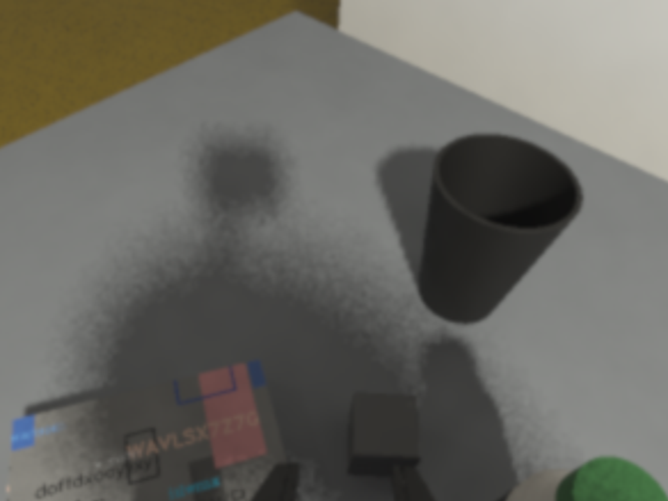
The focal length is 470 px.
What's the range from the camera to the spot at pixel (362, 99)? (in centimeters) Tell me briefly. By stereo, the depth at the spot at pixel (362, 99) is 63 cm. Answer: The camera is 63 cm from the spot at pixel (362, 99).
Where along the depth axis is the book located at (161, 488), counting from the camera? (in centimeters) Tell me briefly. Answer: It's 28 cm away.
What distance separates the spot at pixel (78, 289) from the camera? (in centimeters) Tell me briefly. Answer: The camera is 40 cm from the spot at pixel (78, 289).
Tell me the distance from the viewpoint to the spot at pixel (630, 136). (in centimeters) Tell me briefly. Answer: The camera is 69 cm from the spot at pixel (630, 136).
